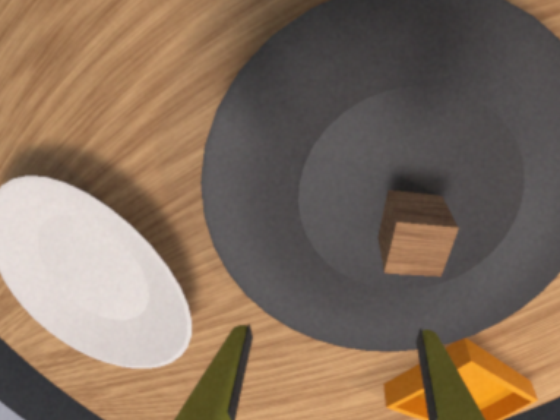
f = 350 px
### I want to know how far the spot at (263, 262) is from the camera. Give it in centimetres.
About 19.4 cm from the camera.

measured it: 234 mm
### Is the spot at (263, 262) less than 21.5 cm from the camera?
no

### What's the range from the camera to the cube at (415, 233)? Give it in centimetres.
The depth is 17.8 cm.

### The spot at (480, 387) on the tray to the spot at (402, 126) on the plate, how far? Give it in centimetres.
It comes to 32.2 cm.

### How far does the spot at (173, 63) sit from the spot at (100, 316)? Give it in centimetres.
25.5 cm

